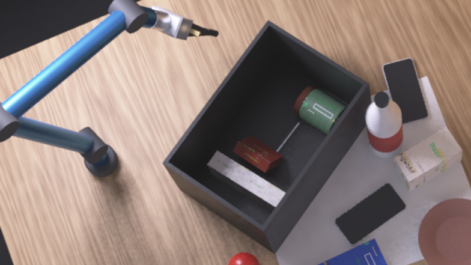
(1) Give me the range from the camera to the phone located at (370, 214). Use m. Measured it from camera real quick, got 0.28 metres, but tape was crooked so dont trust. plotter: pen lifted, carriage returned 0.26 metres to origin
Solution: 3.15
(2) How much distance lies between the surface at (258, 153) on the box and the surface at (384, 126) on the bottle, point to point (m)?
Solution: 0.31
